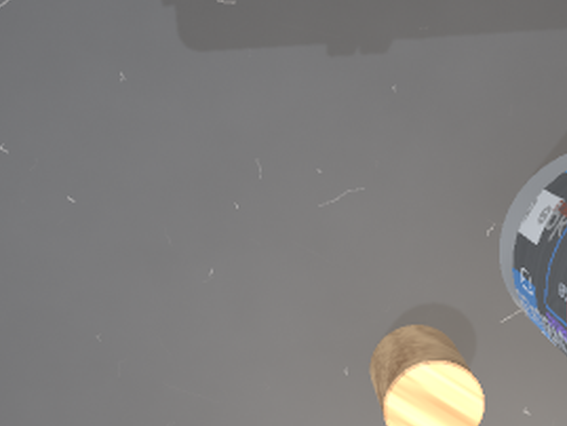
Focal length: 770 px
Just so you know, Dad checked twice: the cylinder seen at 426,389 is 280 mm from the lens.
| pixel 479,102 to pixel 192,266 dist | 128 mm |
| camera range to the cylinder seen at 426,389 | 280 mm |
